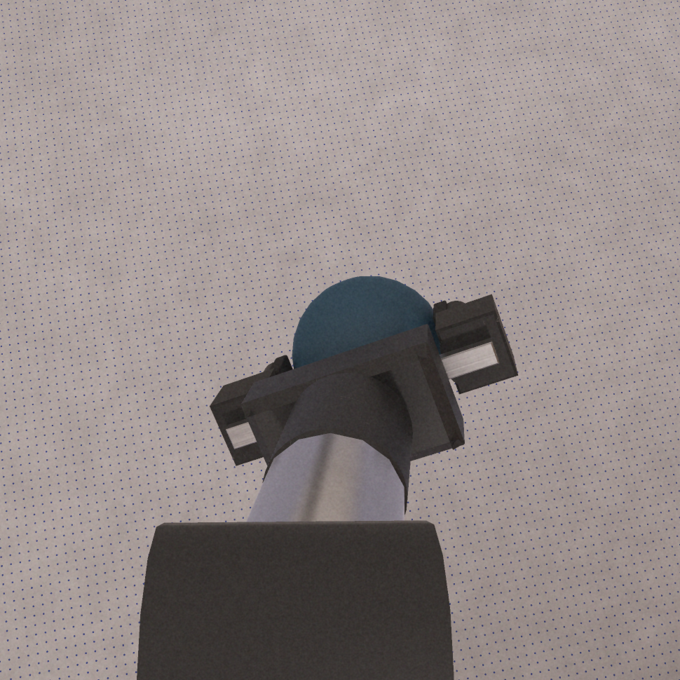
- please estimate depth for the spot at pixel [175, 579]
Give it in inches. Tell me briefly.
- 7.1 inches or so.
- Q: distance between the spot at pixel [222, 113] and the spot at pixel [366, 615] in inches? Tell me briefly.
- Close to 56 inches.
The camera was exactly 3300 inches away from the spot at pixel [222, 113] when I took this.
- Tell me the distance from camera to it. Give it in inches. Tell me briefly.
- That 3300 inches doesn't fit this picture. I'd estimate 59.8 inches.
